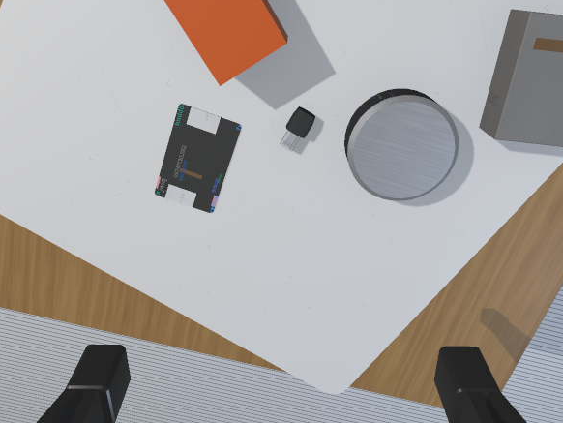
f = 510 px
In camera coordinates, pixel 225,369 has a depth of 1405 mm.
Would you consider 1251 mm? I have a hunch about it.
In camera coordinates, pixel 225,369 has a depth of 1405 mm.
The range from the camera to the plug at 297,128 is 405 mm.
